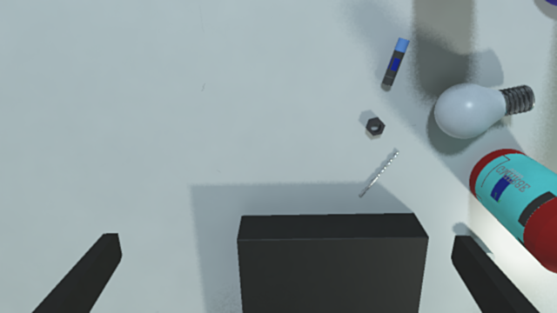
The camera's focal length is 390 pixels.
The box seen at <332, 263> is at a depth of 39.7 cm.
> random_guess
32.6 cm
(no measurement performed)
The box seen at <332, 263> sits 39.7 cm from the camera.
